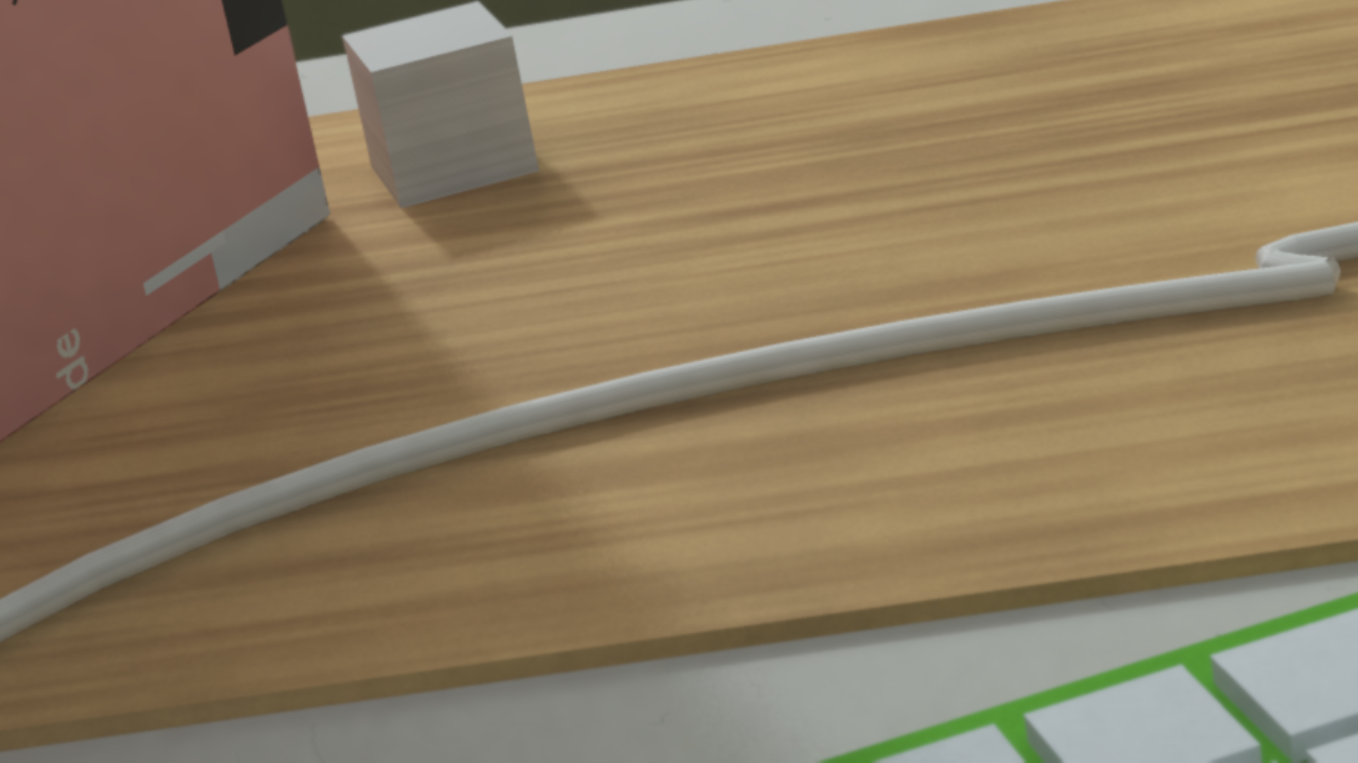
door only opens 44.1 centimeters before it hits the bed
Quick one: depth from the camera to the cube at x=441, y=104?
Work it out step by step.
True size ≈ 2.6 cm
Edges: (362, 124), (521, 84)
Size in the image = √((521 - 362)² + (124 - 84)²) = 164 px
Focal length ≈ 2970 px
Depth = focal length · true size / size in the image = 2970 · 2.6 / 164 = 47.1 cm
